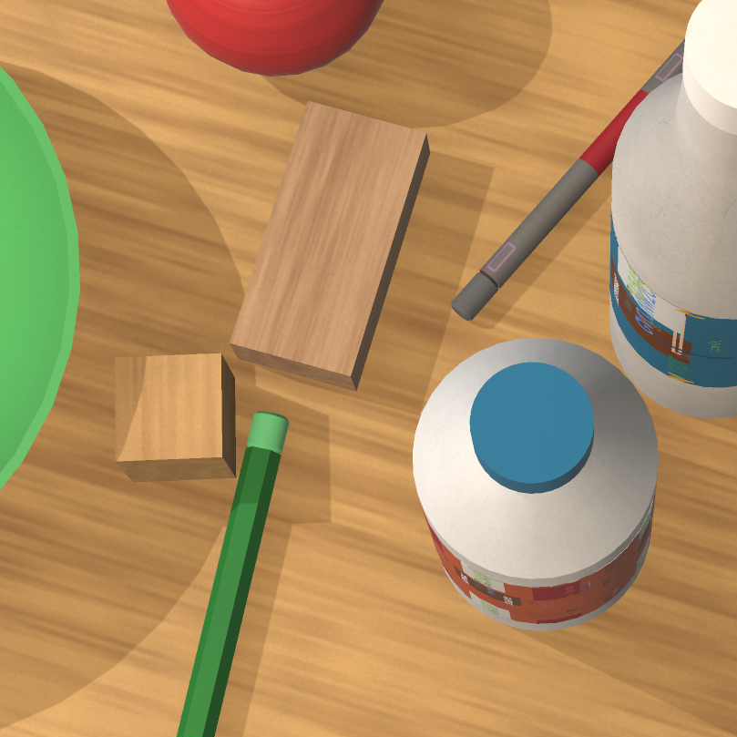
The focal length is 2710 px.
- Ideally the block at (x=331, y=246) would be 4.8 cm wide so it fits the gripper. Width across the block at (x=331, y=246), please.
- 3.9 cm
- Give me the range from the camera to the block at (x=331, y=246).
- 78.4 cm
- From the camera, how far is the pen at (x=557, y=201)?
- 79.8 cm
